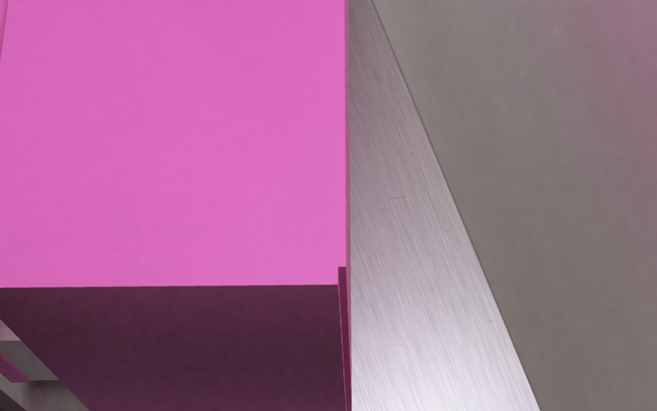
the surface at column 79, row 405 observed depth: 30.1 inches
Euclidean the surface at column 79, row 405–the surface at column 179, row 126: 12.1 inches
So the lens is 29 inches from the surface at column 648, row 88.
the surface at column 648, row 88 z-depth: 29 inches
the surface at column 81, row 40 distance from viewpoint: 20.3 inches
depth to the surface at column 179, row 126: 19.5 inches
